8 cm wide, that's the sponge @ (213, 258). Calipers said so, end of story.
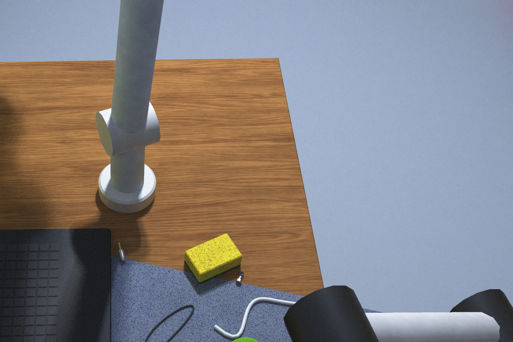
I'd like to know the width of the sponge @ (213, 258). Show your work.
Actual size = 8.0 cm (from the question)
There's nothing to calculate: the width is 8.0 cm.
